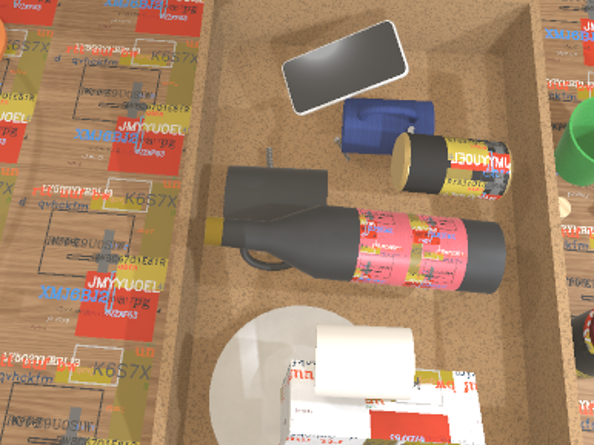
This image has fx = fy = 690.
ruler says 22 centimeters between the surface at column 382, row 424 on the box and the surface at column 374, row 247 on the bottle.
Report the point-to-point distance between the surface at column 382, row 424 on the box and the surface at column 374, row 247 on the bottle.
Straight line: 22 centimeters.

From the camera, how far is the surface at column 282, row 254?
Depth: 91.4 centimeters.

